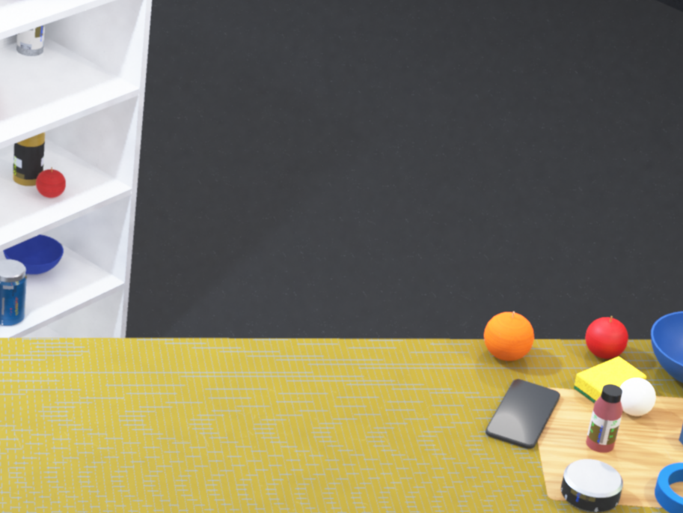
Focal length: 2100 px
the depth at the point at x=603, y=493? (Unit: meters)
Approximately 2.92 m.
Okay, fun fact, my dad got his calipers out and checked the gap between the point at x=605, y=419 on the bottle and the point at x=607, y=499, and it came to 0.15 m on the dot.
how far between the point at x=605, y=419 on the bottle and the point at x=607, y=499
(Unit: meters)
Straight line: 0.15 m.
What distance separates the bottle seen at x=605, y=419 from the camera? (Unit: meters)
Depth: 3.07 m.
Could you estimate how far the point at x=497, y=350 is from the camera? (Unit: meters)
The camera is 3.25 m from the point at x=497, y=350.
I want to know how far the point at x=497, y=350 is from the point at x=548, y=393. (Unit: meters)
It comes to 0.11 m.
